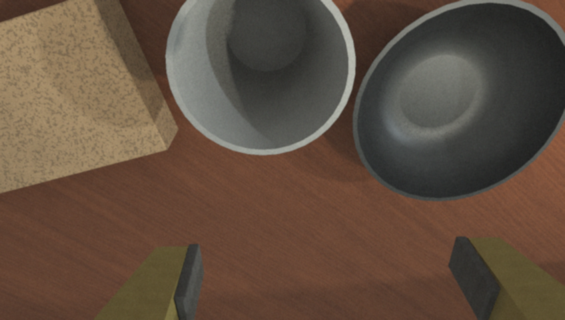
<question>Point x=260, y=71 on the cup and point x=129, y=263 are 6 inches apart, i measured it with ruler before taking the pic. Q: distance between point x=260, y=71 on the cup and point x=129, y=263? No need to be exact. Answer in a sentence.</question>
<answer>A straight line from point x=260, y=71 on the cup to point x=129, y=263 would be 6 inches long.</answer>
